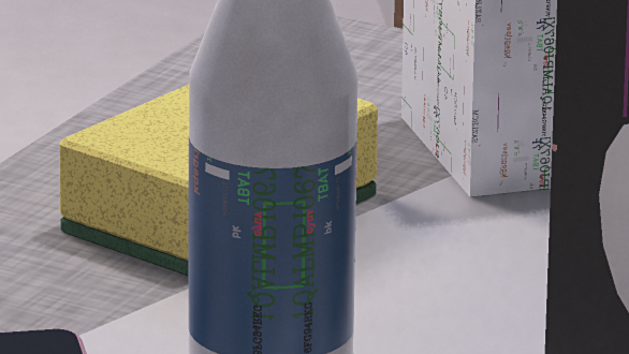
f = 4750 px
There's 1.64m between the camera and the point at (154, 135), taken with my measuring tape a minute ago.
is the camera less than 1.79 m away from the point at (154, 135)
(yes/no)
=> yes
